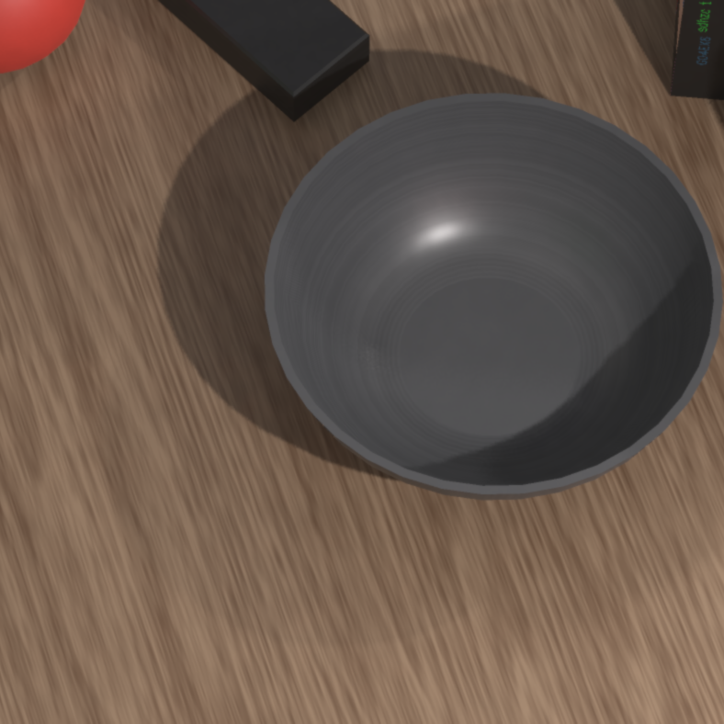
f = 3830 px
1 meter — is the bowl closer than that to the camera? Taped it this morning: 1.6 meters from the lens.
no

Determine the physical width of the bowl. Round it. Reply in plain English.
0.2 meters

